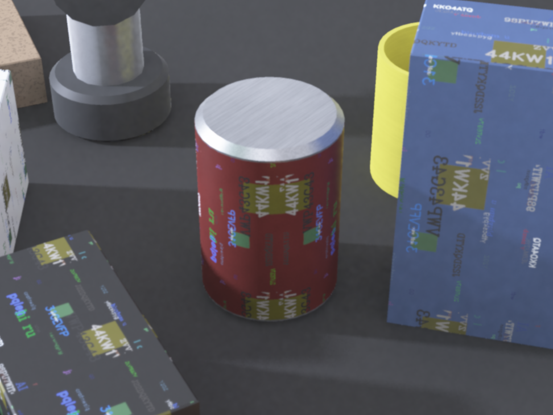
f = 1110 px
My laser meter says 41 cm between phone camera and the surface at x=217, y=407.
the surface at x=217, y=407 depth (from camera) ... 41 cm
